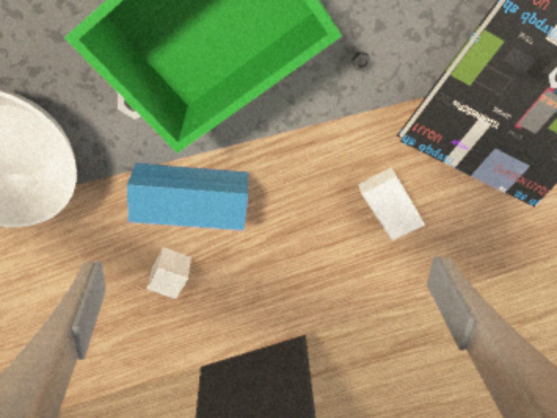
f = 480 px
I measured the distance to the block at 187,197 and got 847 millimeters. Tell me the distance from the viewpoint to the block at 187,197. 847 millimeters
